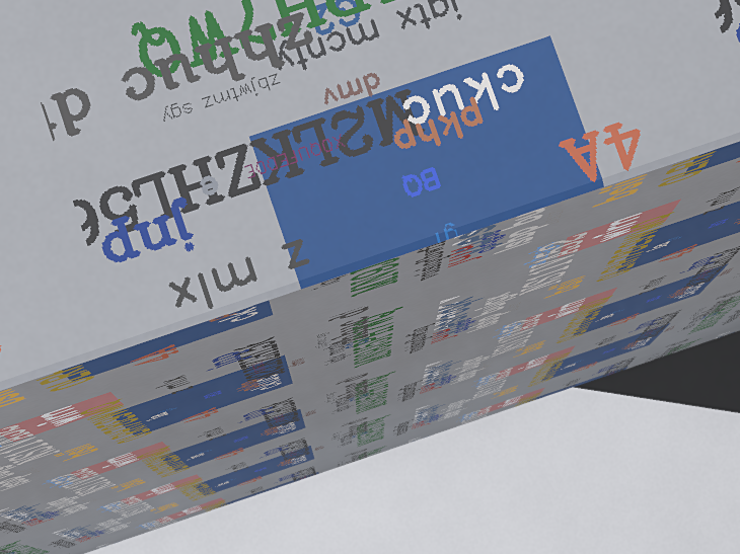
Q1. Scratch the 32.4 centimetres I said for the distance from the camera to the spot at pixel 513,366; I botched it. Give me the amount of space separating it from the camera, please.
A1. 41.7 centimetres

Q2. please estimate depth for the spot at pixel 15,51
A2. 25 centimetres

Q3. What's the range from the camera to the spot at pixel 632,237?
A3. 29.8 centimetres

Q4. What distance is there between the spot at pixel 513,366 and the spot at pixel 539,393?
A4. 8.5 centimetres

